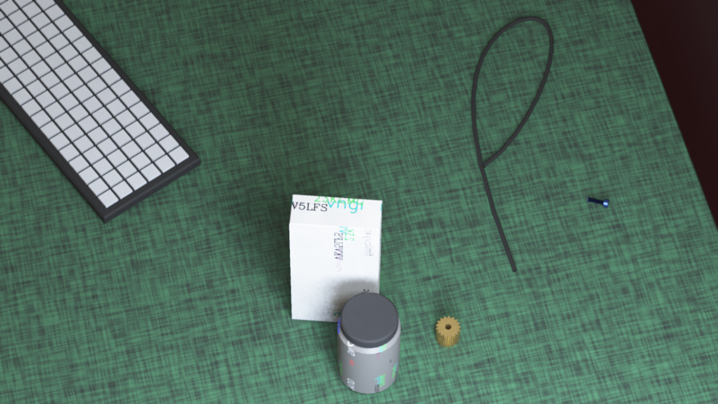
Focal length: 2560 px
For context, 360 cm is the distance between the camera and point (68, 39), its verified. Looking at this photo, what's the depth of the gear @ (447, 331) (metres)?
3.34 m
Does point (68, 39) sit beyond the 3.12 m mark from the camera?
yes
